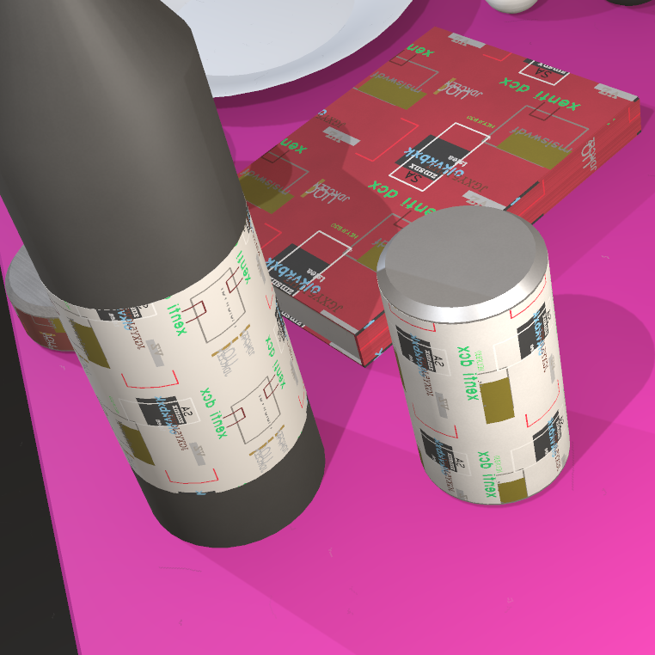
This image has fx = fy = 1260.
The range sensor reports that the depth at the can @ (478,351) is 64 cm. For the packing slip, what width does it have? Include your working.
Distance from the camera = 64.0 cm (as stated)
Endpoints: (399, 371), (557, 339)
Size in pixels = sqrt((557 - 399)**2 + (371 - 339)**2) = 161 px
Actual size = distance from the camera * size in pixels / focal length = 64.0 * 161 / 1260 = 8.2 cm
